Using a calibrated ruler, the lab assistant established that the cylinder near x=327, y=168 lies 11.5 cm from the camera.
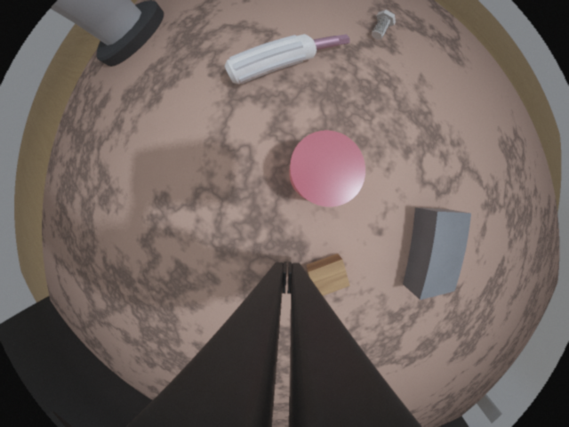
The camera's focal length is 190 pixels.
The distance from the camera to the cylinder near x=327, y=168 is 11.5 cm.
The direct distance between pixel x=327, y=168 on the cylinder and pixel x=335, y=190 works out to 1.5 cm.
